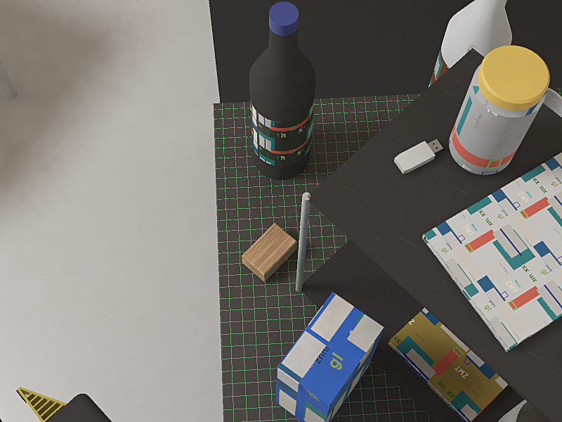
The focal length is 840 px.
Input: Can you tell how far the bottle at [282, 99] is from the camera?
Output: Maybe 36.5 inches.
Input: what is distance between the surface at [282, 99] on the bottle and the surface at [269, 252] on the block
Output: ~8 inches
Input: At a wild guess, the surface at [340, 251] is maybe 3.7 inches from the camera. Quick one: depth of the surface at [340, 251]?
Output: Maybe 41.5 inches.
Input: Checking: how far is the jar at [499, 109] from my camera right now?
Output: Roughly 27.7 inches from the viewpoint.
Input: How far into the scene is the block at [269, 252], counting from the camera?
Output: Looks like 40.6 inches.
